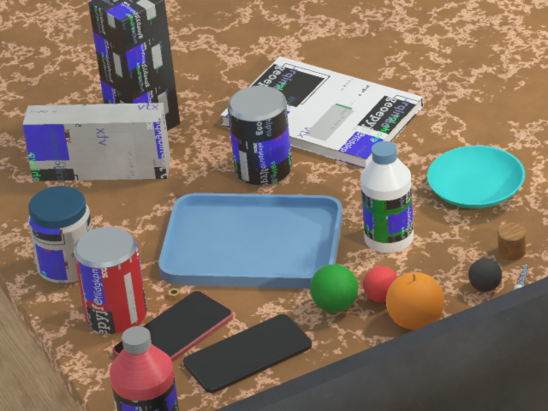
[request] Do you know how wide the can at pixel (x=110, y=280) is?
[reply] The true width of the can at pixel (x=110, y=280) is 7 centimetres.
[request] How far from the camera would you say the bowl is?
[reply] The bowl is at a depth of 270 centimetres.
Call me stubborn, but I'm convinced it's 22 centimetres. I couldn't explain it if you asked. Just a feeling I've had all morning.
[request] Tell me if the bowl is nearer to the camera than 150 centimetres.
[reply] no
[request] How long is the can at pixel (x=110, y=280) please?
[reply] The true length of the can at pixel (x=110, y=280), not its pixel size, is 13 centimetres.
